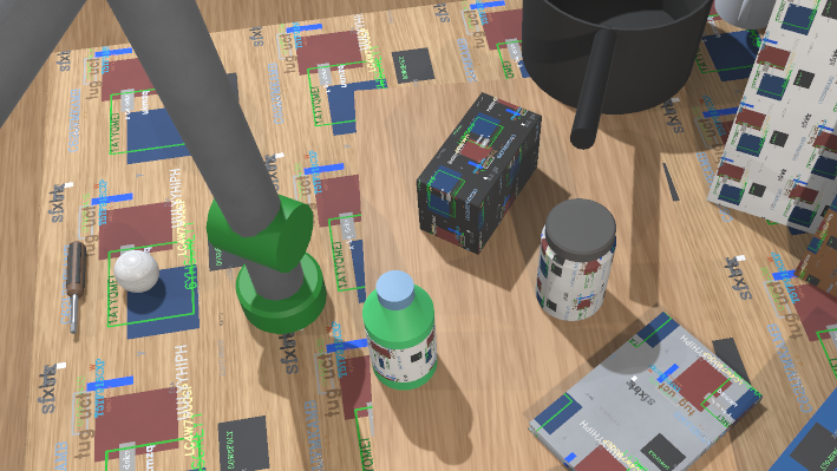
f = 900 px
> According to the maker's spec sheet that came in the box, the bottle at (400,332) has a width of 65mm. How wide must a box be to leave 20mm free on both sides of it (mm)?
That comes to 105mm.
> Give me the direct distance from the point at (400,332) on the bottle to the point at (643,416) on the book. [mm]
I get 261mm.
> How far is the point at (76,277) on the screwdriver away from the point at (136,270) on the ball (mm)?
Straight line: 79mm.
